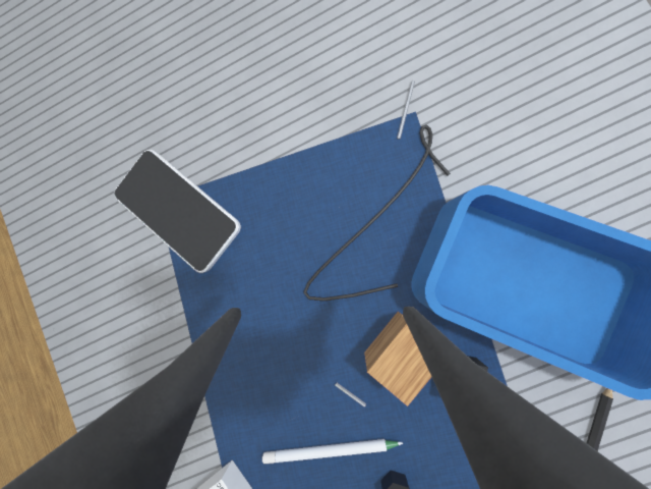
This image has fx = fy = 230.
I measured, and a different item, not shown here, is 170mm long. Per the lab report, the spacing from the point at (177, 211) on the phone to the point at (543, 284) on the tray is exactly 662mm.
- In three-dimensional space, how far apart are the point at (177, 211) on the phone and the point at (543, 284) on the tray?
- 662mm
